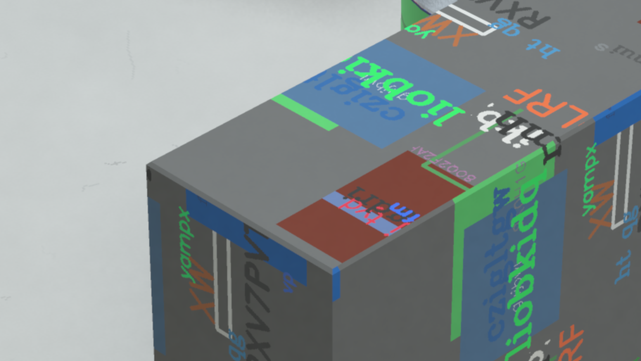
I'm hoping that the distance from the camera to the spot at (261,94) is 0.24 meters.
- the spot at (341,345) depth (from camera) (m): 0.61
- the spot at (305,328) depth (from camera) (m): 0.61
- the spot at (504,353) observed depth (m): 0.65
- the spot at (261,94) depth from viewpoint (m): 0.96
